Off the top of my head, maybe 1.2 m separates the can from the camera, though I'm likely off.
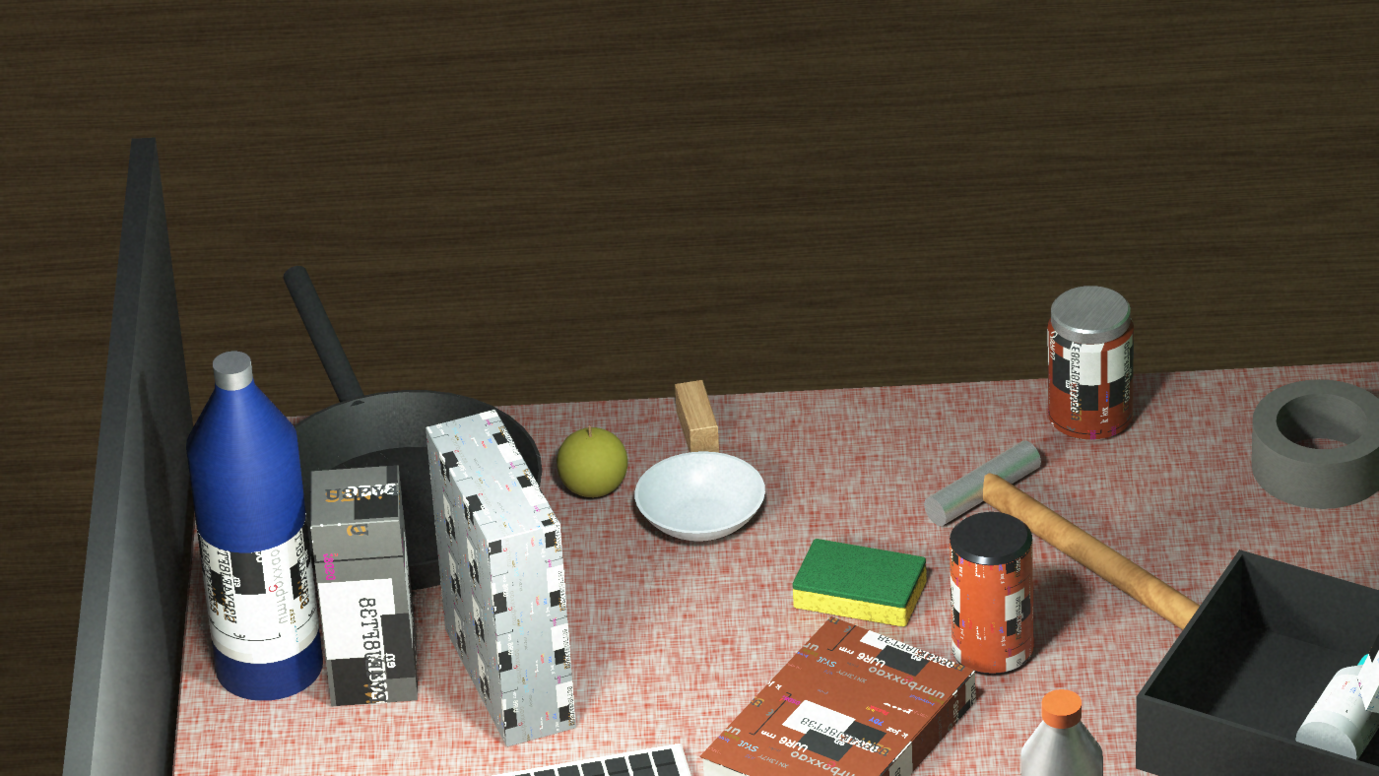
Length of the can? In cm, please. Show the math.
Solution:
Depth ≈ 423.2 cm
Endpoints: (991, 512), (991, 674)
Span in pixels = 674 − 512 = 162 px
Focal length ≈ 5270 px
Actual span = depth × span in pixels / focal length = 423.2 × 162 / 5270 = 13.0 cm
